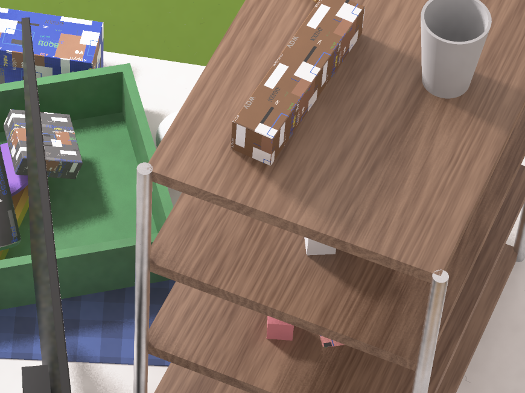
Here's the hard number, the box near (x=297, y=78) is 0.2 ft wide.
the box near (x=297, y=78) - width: 0.2 ft
